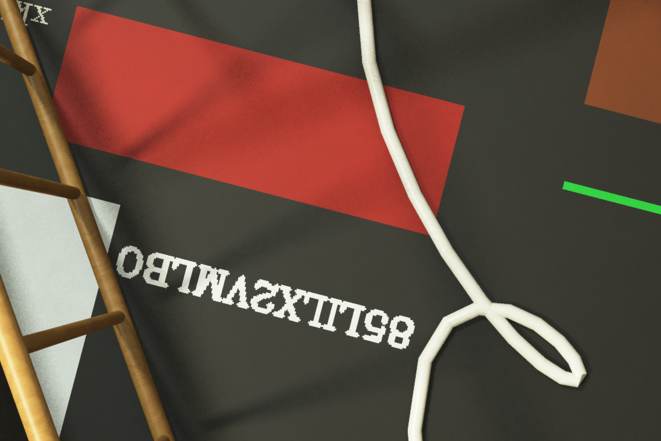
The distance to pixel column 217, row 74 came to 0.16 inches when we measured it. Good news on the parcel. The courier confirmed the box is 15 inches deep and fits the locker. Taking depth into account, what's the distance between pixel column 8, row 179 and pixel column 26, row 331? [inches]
roughly 5.6 inches

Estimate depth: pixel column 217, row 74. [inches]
It looks closer to 22.4 inches, so I'd double-check that 0.16 inches.

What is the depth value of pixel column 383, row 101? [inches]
roughly 22.2 inches

